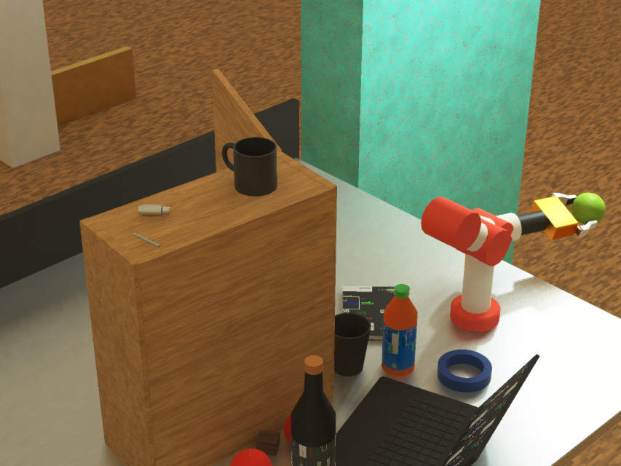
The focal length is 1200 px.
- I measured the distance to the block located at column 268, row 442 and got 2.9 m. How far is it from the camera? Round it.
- 2.9 m
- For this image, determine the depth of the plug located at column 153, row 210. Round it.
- about 2.6 m
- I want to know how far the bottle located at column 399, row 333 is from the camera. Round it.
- about 3.1 m
